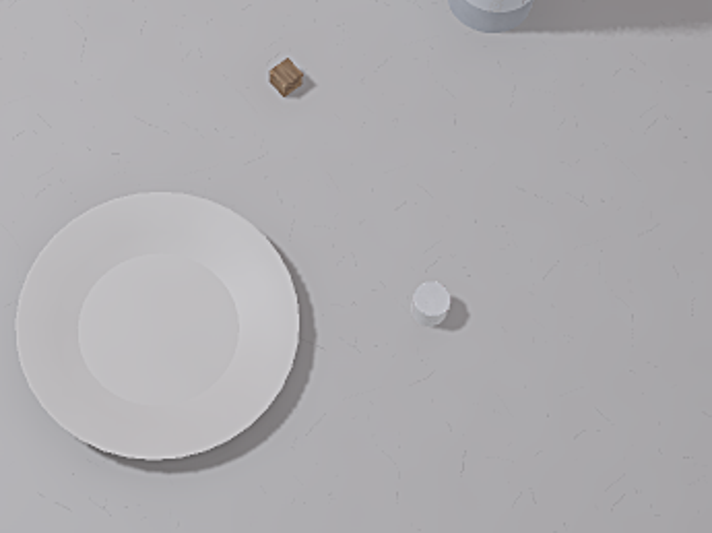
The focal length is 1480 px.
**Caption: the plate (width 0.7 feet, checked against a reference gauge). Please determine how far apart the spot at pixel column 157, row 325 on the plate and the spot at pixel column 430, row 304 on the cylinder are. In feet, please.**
0.7 feet

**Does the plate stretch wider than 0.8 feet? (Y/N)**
N

